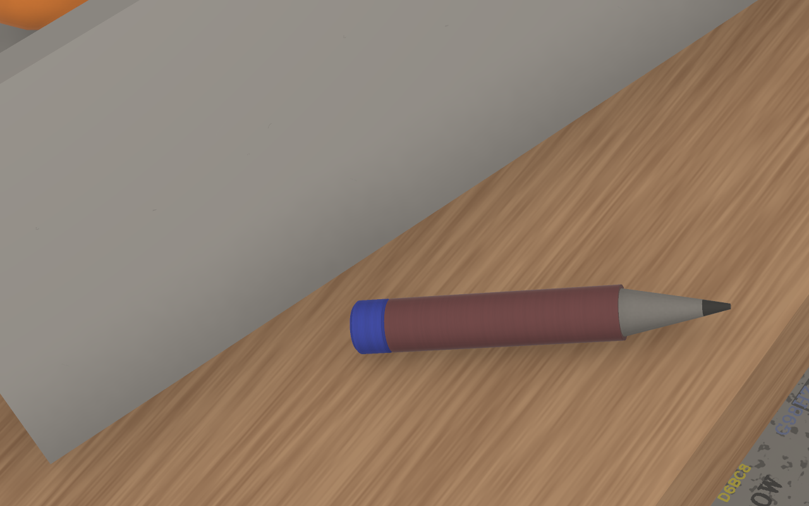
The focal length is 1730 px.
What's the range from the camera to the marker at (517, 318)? around 47 centimeters
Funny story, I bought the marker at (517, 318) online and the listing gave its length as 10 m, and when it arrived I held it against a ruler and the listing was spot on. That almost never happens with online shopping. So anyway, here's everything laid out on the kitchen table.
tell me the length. That 10 m doesn't fit this picture. I'd estimate 10.5 centimeters.
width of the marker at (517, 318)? around 1.5 centimeters
